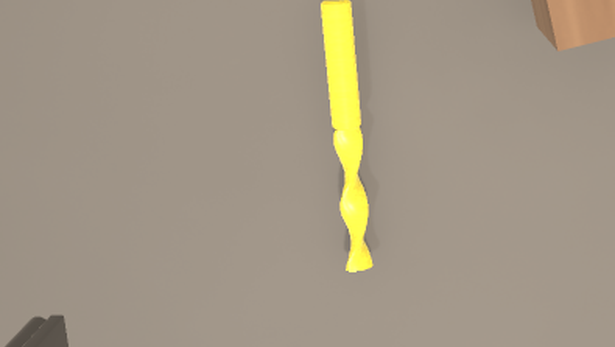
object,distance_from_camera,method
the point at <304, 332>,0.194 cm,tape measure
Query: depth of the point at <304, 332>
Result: It looks closer to 0.194m, so I'd double-check that 0.194 cm.
